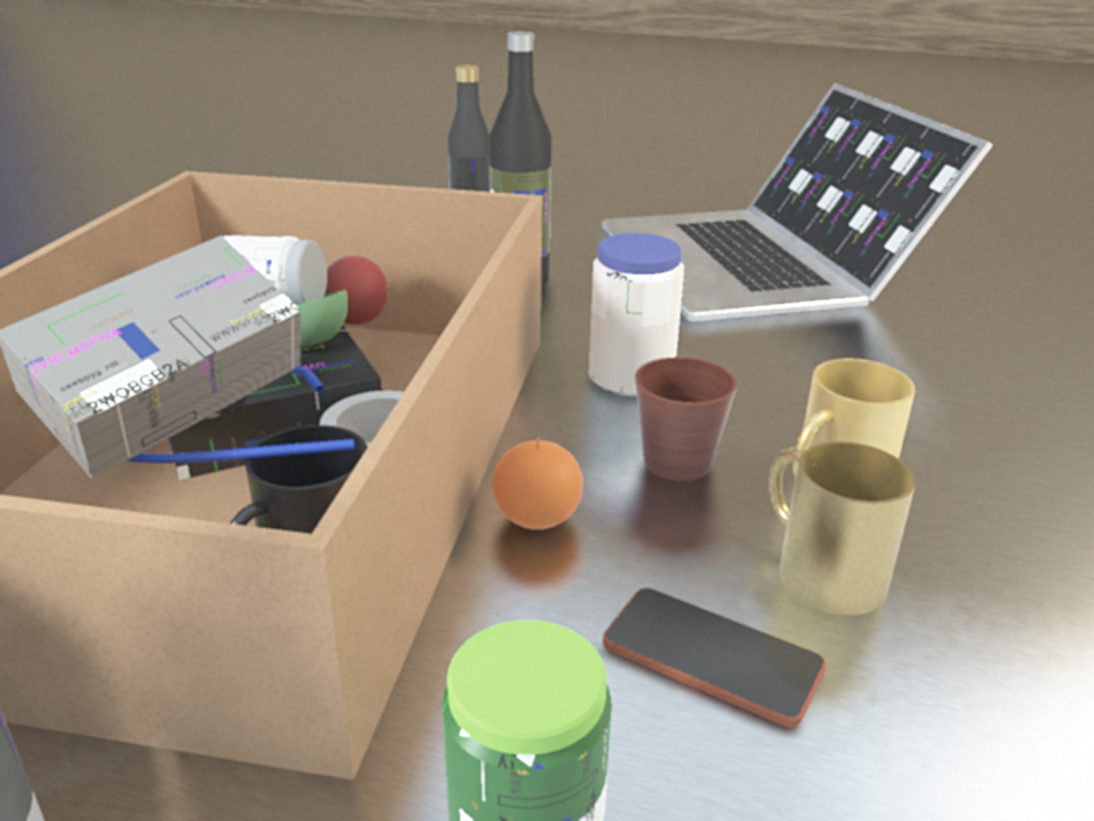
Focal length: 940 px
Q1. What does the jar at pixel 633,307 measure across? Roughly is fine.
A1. 8 cm

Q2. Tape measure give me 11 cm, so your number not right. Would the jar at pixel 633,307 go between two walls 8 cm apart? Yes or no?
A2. No

